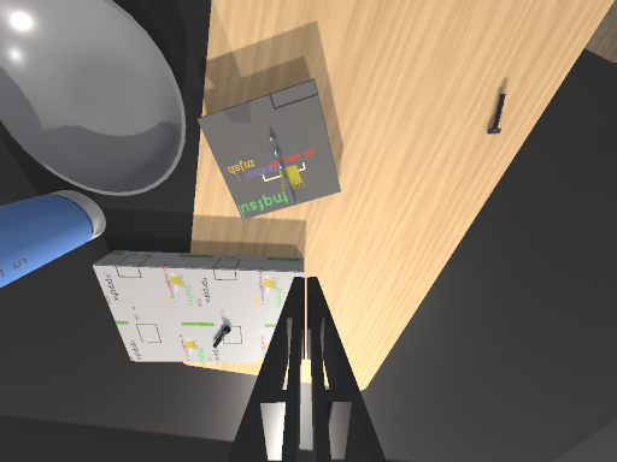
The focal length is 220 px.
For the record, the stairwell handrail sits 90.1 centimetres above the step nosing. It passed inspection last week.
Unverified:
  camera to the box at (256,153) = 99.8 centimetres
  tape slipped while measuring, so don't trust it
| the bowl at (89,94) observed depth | 18.2 centimetres |
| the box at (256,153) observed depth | 18.7 centimetres |
